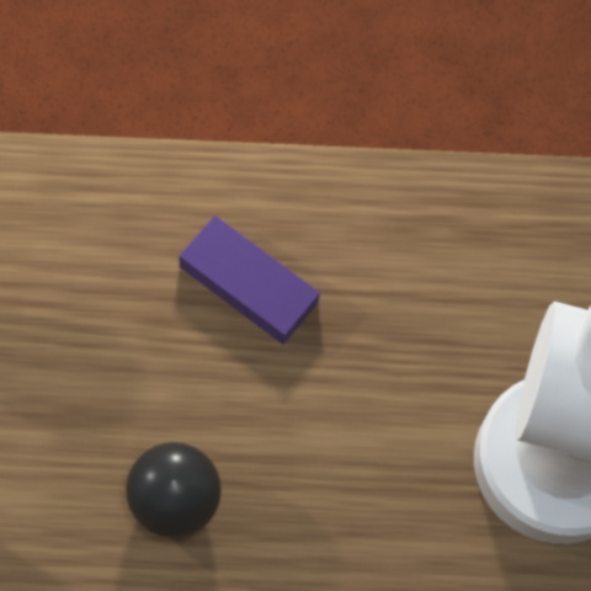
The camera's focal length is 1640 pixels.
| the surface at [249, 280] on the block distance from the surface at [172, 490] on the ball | 18.4 cm. |
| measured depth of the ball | 110.9 cm. |
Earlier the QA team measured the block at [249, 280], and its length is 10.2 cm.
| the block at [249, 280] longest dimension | 10.2 cm. |
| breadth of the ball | 6.5 cm. |
